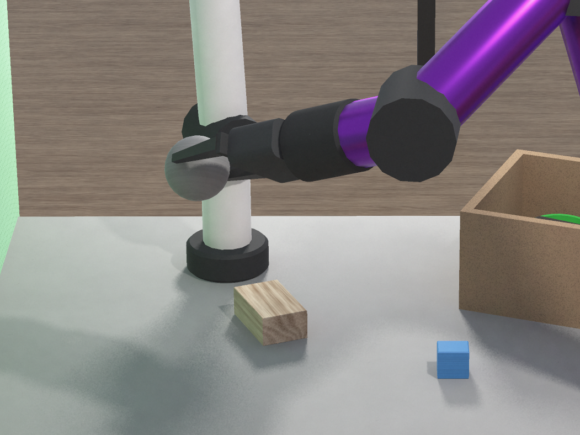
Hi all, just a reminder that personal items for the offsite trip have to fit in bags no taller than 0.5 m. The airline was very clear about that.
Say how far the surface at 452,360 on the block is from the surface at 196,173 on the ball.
Around 0.4 m
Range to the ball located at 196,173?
Around 2.6 m
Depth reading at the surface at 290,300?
Around 2.9 m
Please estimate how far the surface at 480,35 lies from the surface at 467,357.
Around 0.5 m
